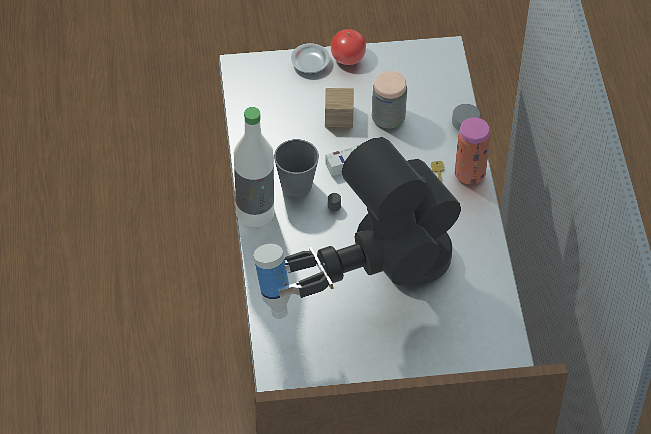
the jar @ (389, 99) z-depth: 3.7 m.
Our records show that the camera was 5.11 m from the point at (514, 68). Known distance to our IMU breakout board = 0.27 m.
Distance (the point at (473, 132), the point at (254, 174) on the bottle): 0.44 m.
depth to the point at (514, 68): 5.11 m.
